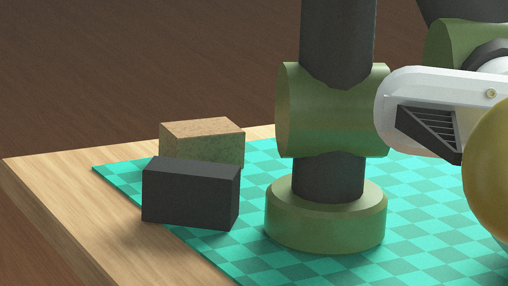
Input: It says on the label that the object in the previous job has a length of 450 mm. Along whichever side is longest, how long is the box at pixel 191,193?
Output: 74 mm
